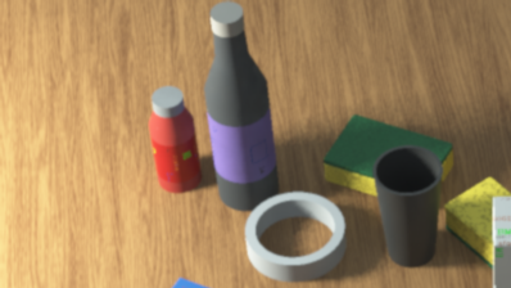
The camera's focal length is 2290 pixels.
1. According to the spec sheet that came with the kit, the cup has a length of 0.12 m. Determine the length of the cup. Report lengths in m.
0.12 m.
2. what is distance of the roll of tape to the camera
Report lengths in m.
2.19 m.
